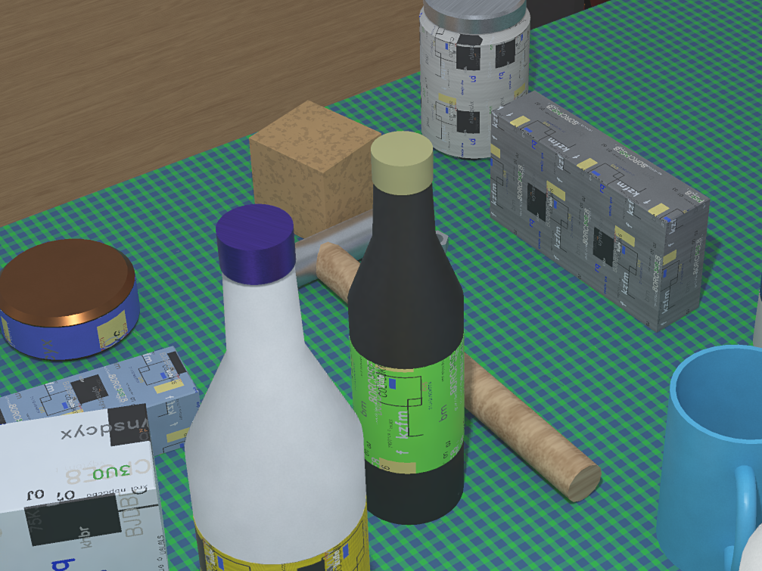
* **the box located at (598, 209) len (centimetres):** 16.9
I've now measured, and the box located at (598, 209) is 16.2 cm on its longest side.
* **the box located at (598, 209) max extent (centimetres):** 16.2
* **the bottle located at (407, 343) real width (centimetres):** 5.6
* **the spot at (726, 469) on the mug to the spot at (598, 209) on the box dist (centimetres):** 24.4
